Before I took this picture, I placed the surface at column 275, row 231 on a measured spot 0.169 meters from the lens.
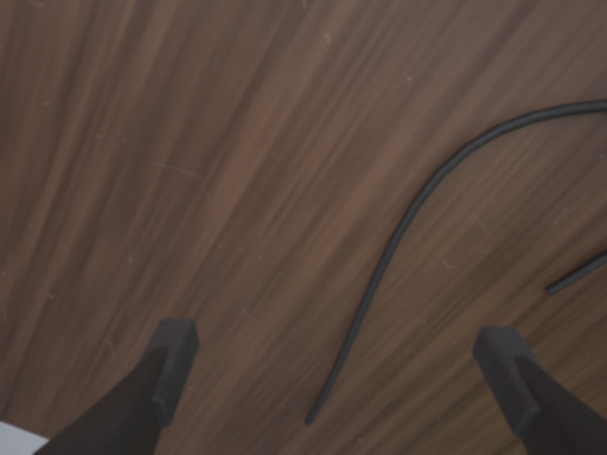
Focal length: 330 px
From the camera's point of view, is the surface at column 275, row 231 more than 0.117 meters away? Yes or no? Yes
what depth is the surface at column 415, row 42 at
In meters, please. 0.134 meters
